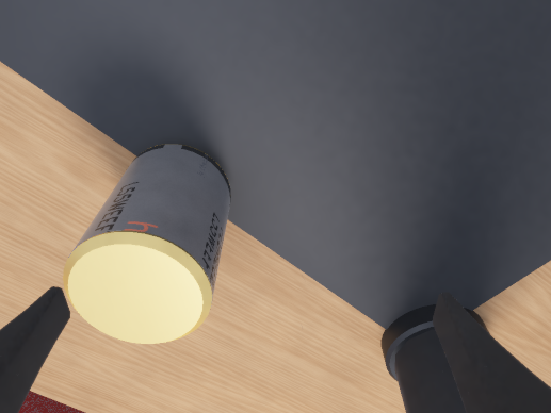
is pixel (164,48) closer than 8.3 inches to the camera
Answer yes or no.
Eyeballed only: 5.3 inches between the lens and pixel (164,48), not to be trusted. no
